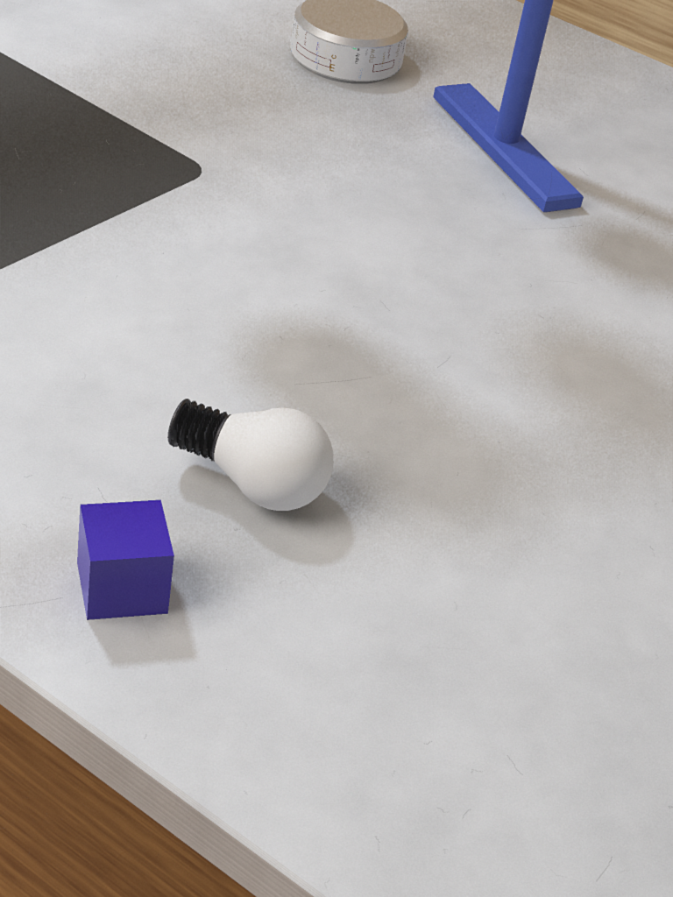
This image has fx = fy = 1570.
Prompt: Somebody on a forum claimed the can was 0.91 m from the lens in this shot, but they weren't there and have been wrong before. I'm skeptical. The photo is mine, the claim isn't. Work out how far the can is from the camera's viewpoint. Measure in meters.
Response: 1.132 m

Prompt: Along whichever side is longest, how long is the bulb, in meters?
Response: 0.075 m

